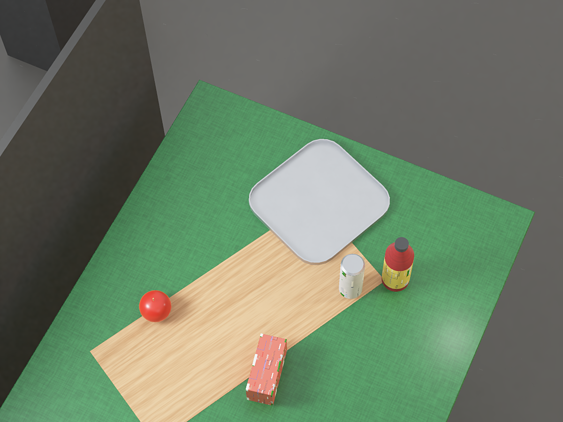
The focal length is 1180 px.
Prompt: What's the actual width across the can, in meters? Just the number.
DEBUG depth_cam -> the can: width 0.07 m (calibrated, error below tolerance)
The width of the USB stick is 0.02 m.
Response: 0.07

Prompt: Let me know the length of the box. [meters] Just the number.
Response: 0.2

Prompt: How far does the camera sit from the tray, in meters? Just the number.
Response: 3.8

